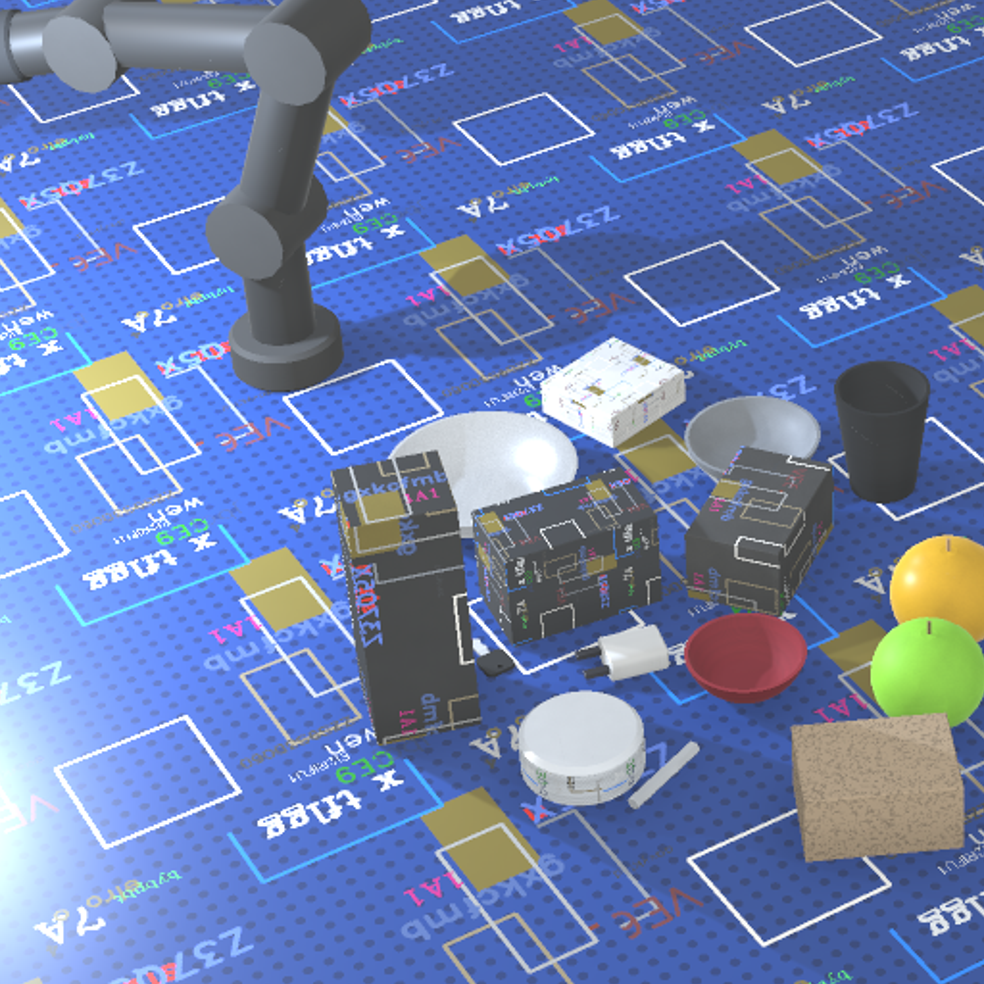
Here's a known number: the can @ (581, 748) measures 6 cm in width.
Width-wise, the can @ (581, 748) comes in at 6 cm.
